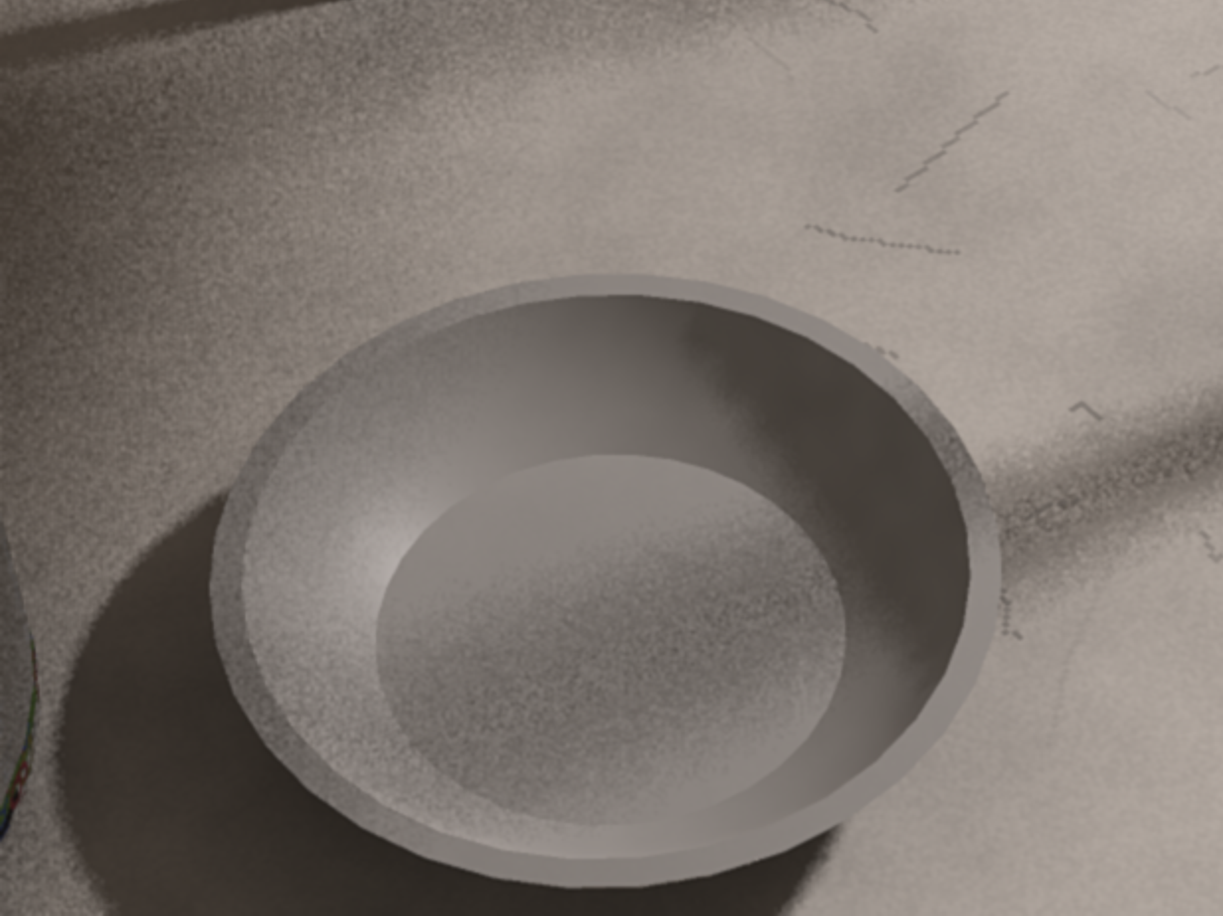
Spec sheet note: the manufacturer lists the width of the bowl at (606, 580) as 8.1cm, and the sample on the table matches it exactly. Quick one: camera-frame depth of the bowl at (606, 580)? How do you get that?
True span = 8.1 cm, as given
Opposite edges: (210, 580), (1000, 580)
Apparent span = 1000 − 210 = 790 px
Focal length ≈ 3350 px
Depth = focal length × true span ÷ apparent span = 3350 × 8.1 ÷ 790 = 34.3 cm
